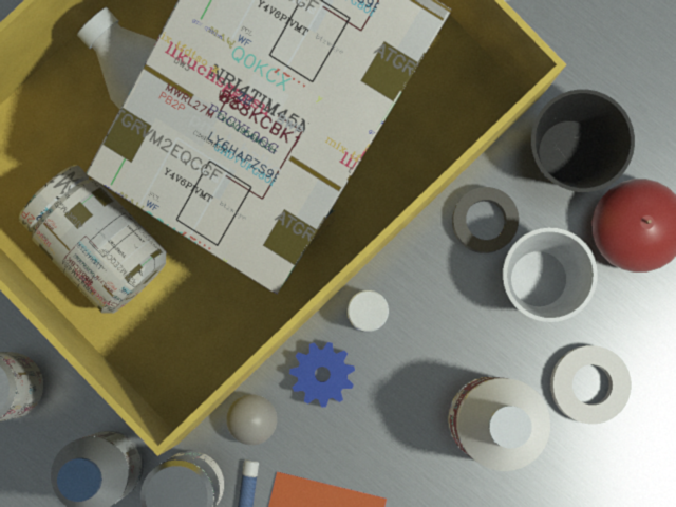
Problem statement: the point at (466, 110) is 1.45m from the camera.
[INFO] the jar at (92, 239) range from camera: 1.37m
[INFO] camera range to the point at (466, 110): 1.45m
